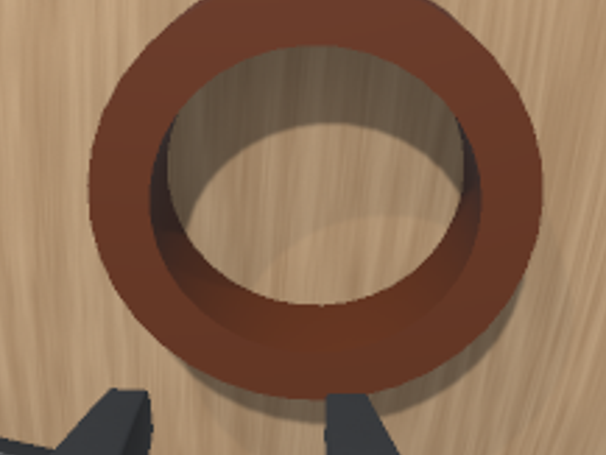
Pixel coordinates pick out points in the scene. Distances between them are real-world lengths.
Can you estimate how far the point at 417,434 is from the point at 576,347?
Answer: 0.055 meters
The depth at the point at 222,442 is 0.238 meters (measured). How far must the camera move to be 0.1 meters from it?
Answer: 0.138 meters
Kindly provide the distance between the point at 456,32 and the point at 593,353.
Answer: 0.112 meters
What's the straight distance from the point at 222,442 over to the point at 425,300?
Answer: 0.085 meters
